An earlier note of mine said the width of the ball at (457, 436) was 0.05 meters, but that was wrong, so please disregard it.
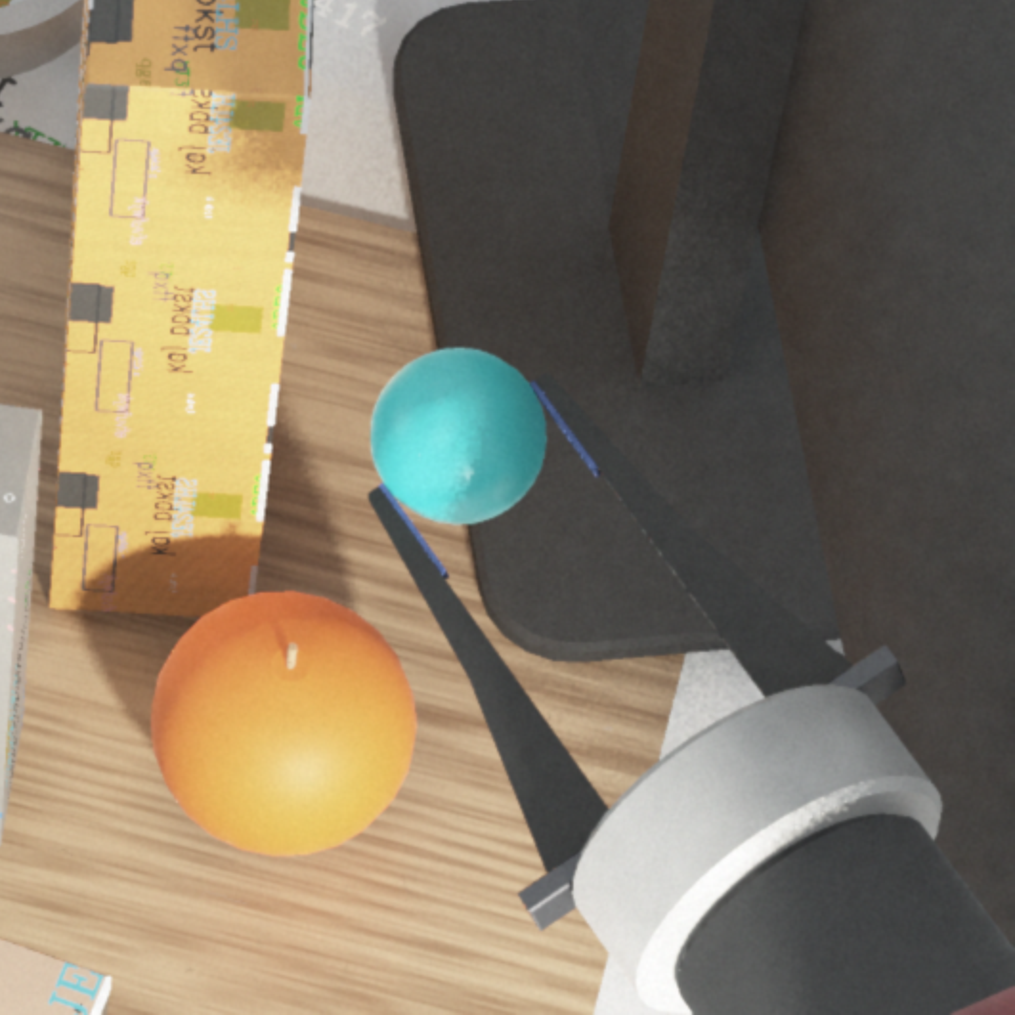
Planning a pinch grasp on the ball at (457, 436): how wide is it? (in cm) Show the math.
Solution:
Distance from the camera ≈ 182.0 cm
Edge pixels: (371, 436), (545, 436)
Span in the image = 545 - 371 = 174 px
Focal length ≈ 7540 px
Actual span = distance from the camera · span in the image / focal length = 182.0 · 174 / 7540 = 4.2 cm
